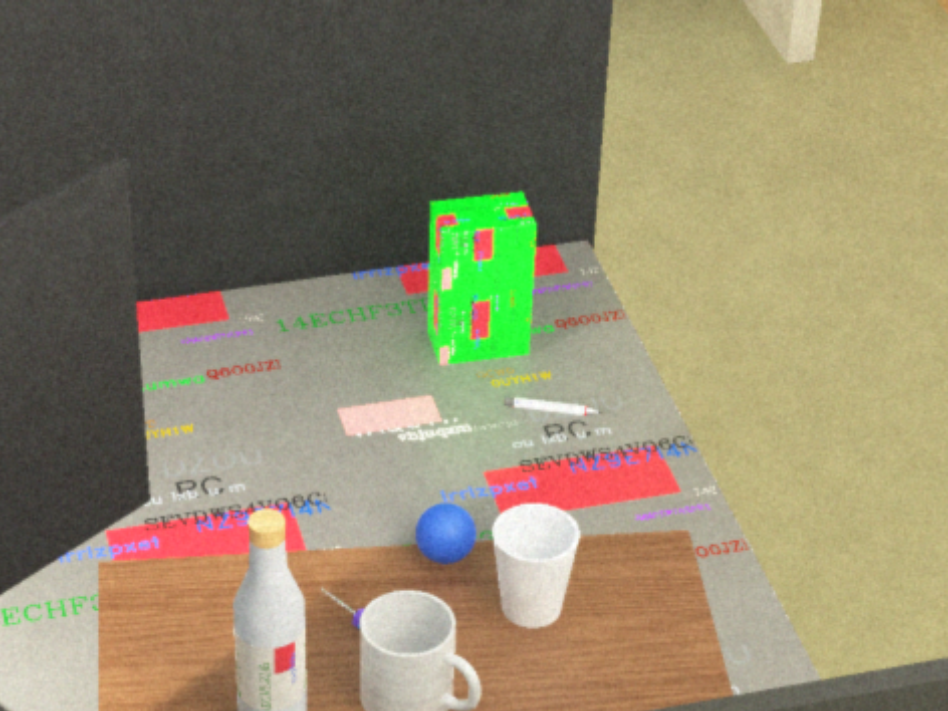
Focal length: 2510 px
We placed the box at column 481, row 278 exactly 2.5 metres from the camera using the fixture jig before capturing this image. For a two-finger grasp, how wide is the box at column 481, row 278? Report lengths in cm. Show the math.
Depth = 250.0 cm (your figure)
Endpoints: (430, 279), (533, 279)
Size in pixels = 533 - 430 = 103 px
Actual size = depth * size in pixels / focal length = 250.0 * 103 / 2510 = 10.3 cm
